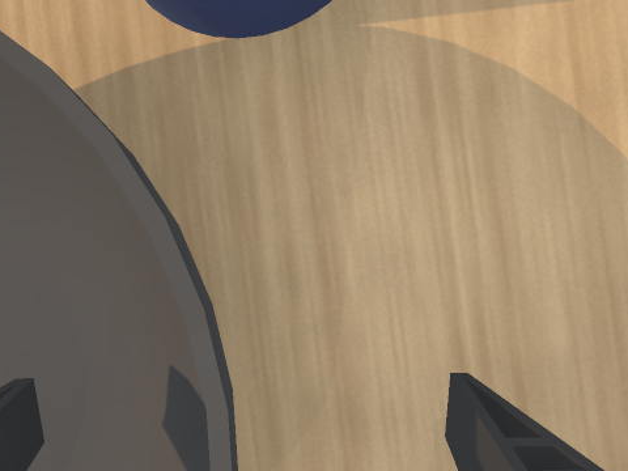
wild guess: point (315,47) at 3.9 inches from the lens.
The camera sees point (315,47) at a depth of 4.5 inches.
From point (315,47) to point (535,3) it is 1.9 inches.
